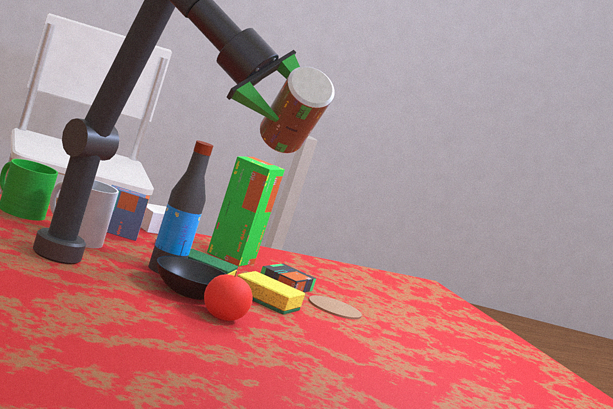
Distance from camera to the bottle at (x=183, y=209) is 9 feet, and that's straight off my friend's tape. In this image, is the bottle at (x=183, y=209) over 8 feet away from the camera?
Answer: yes
